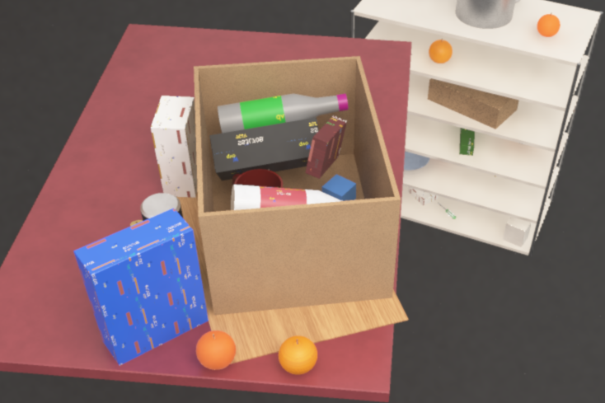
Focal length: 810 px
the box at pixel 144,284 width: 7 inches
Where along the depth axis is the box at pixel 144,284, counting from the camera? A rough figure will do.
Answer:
50 inches
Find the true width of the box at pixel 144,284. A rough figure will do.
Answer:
7 inches
